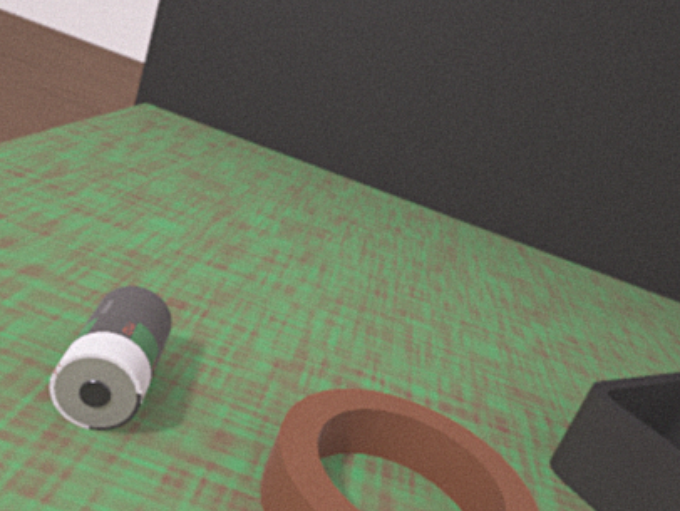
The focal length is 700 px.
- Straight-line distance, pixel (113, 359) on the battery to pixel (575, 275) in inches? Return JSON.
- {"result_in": 22.8}
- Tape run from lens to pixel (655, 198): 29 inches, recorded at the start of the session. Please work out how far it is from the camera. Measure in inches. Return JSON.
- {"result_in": 29}
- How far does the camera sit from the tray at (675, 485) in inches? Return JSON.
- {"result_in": 11.6}
